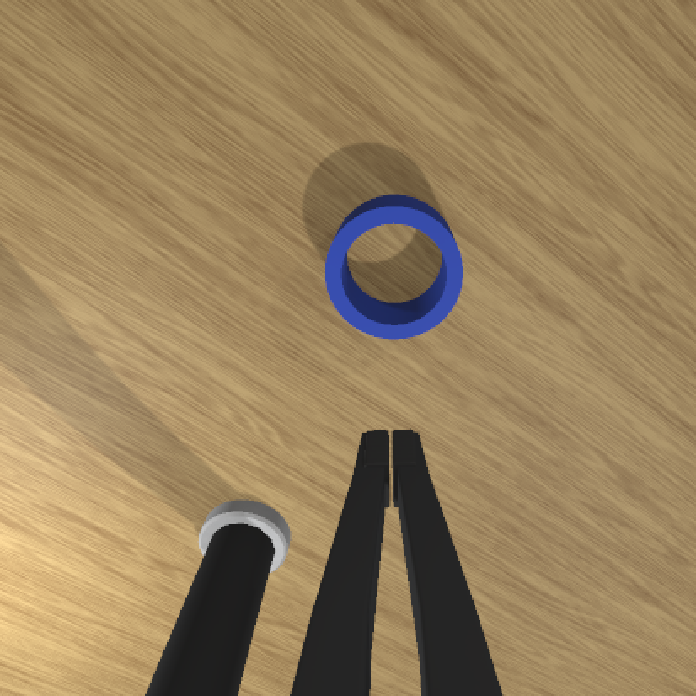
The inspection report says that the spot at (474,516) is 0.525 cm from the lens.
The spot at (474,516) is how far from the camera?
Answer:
Roughly 0.525 metres. The 0.525 cm figure must have the wrong number or unit.
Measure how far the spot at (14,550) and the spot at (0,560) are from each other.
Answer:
Roughly 0.024 metres.
